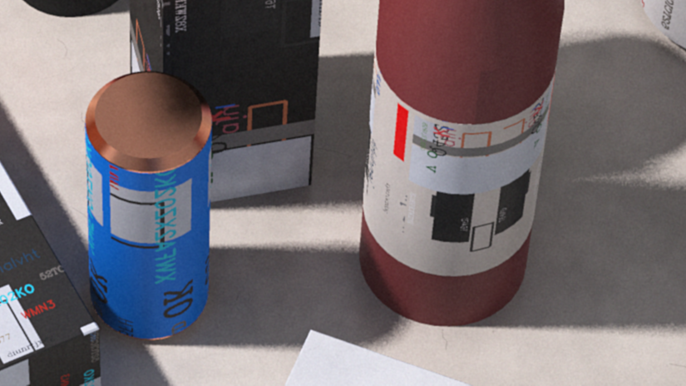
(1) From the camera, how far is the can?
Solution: about 1.42 meters
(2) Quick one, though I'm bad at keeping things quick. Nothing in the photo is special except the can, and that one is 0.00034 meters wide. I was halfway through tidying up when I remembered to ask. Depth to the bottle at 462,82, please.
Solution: about 1.37 meters
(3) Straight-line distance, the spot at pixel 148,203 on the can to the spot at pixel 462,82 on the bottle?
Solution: about 0.15 meters
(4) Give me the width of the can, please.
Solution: About 0.05 meters, going by the photo. Is 0.00034 meters a typo?
